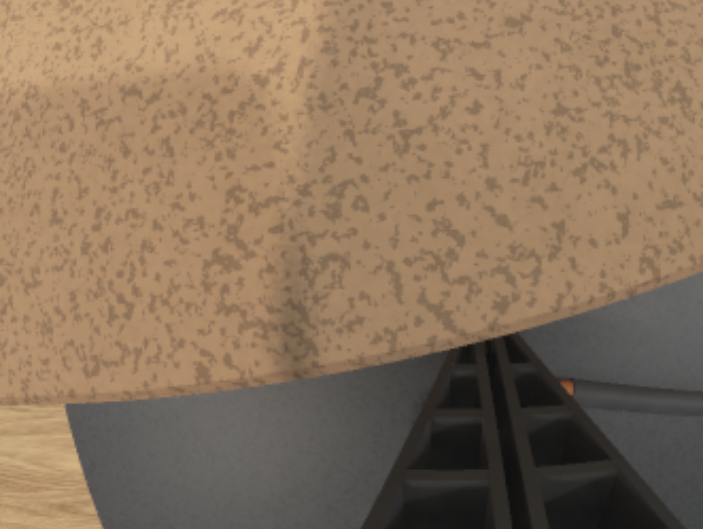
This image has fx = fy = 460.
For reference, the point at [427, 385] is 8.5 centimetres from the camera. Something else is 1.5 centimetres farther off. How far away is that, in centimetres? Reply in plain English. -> That would be 10 centimetres.
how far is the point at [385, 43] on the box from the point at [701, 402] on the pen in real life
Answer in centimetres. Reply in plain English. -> Straight line: 9.3 centimetres.
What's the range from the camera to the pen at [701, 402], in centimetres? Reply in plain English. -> The camera is 7.2 centimetres from the pen at [701, 402].
